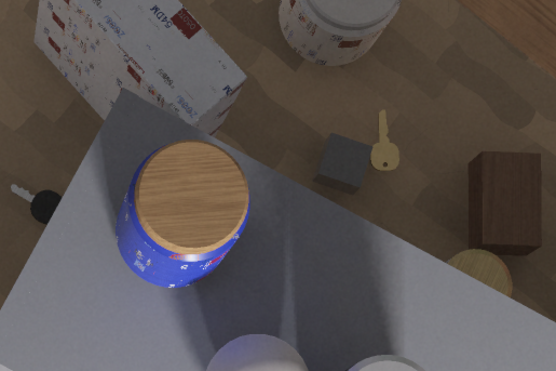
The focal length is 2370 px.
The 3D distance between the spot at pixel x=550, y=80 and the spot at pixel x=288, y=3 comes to 0.23 m.
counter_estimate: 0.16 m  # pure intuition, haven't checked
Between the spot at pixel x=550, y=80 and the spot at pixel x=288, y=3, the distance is 0.23 m.
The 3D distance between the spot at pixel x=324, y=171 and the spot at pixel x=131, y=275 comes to 0.36 m.
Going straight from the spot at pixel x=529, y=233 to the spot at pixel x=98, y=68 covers 0.36 m.
